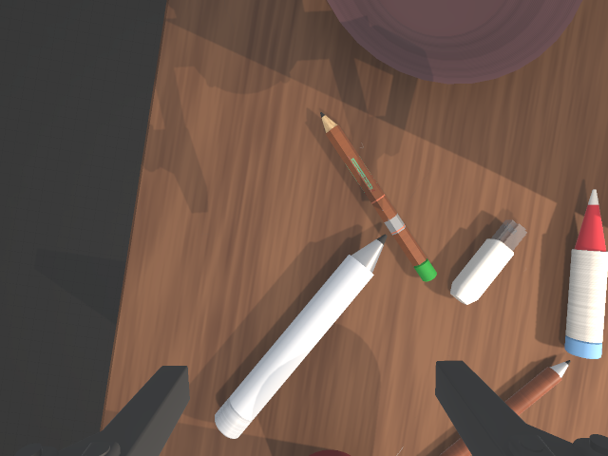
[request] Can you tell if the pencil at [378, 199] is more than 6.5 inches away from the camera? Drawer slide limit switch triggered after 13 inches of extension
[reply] Yes.
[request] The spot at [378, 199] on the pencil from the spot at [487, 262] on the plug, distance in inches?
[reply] About 2.8 inches.
